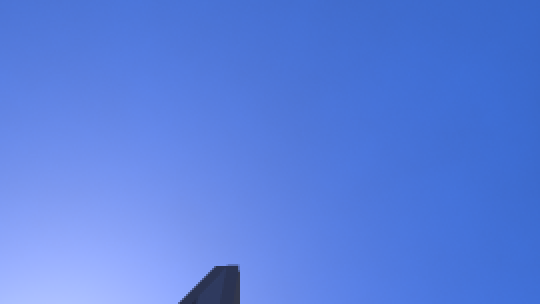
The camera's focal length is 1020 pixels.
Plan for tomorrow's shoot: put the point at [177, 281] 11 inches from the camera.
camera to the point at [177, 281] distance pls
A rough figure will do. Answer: The point at [177, 281] sits 14 inches from the camera.
